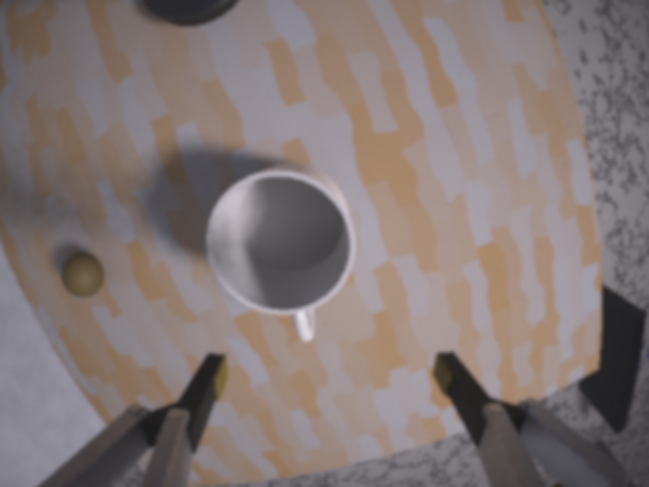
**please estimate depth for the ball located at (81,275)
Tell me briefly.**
The depth is 10.1 inches.

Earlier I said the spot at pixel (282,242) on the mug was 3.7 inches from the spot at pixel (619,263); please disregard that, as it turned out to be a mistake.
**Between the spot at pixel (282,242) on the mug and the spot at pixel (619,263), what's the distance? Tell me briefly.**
The distance is about 67.1 inches.

